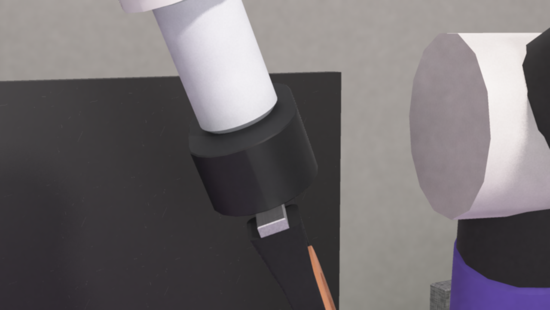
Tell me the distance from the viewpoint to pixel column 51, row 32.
2840 millimetres
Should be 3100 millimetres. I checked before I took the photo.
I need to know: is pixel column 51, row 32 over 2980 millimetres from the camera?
Yes
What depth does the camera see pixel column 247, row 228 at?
414 millimetres
